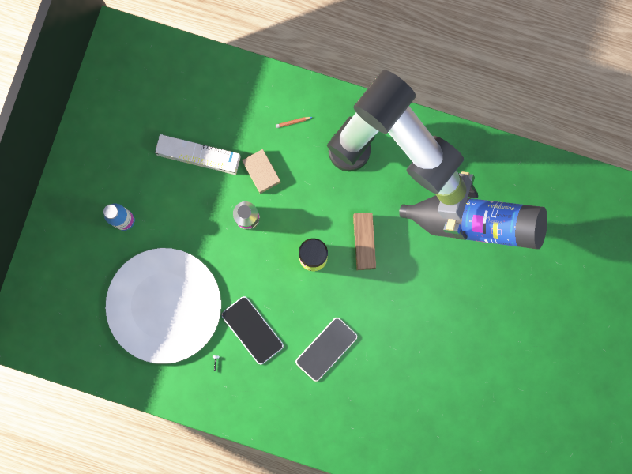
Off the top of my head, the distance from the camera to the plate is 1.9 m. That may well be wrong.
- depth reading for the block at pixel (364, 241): 2.3 m
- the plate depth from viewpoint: 2.33 m
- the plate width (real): 0.26 m
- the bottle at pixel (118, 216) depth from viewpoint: 2.23 m
